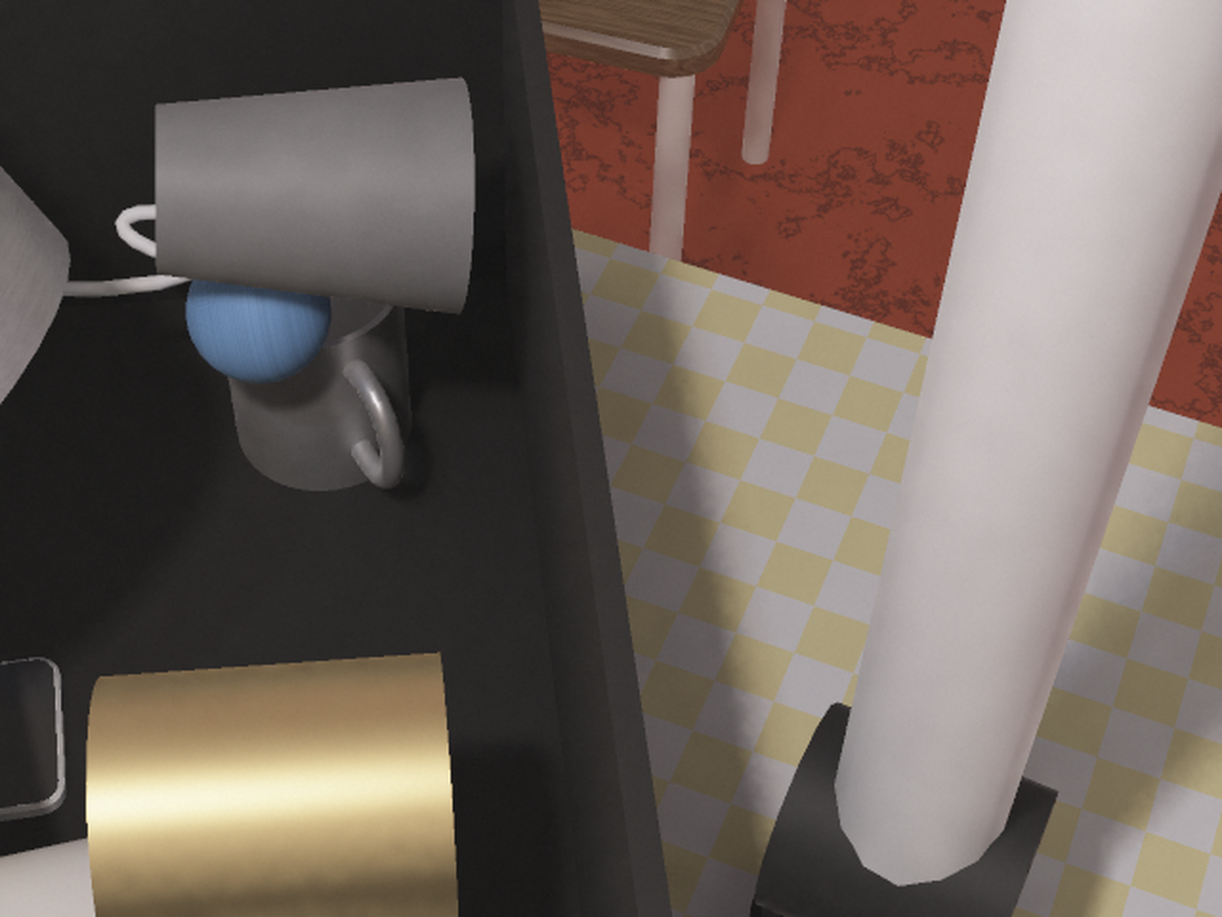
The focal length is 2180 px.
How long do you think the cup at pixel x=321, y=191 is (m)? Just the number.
0.113
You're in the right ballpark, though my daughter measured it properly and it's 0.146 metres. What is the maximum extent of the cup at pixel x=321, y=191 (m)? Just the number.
0.146
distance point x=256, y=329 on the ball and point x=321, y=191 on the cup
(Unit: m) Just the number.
0.102
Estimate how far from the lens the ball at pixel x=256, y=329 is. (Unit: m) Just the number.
1.083
